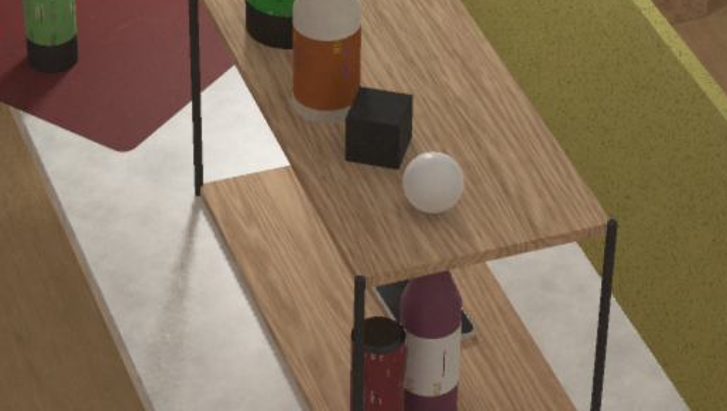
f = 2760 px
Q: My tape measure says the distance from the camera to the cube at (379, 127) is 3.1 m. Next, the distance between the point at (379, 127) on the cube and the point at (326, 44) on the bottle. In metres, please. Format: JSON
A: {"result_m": 0.12}
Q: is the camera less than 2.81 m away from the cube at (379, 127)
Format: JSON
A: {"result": false}
